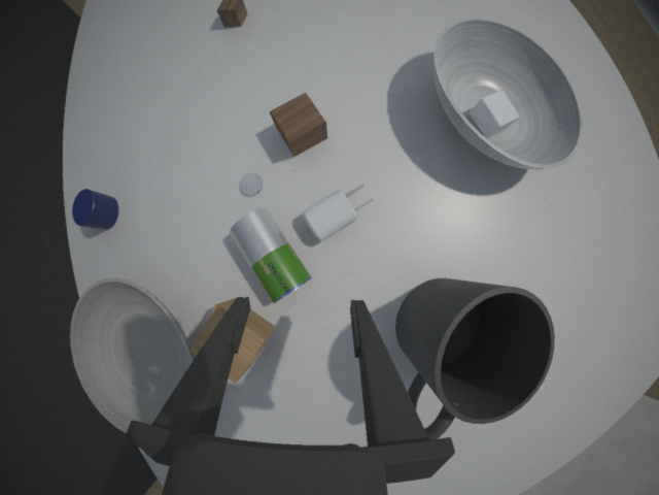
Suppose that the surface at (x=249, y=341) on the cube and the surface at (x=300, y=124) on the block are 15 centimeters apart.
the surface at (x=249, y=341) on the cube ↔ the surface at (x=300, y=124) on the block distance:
15 centimeters.
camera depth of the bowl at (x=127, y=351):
21.3 centimeters.
